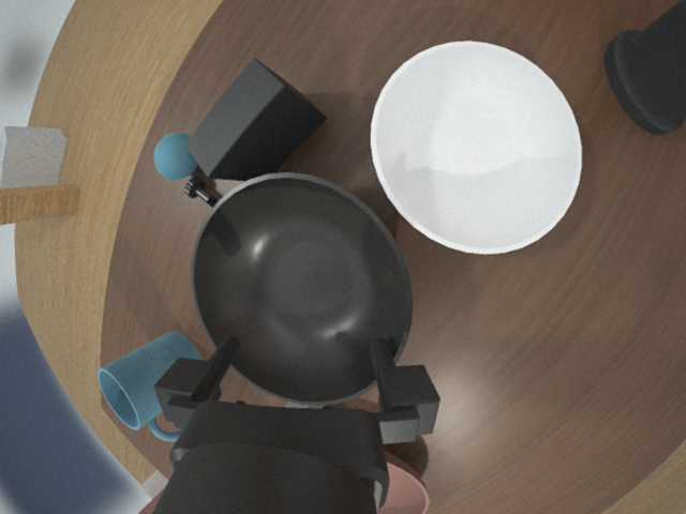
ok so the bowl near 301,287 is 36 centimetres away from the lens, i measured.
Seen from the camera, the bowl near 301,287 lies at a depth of 36 centimetres.
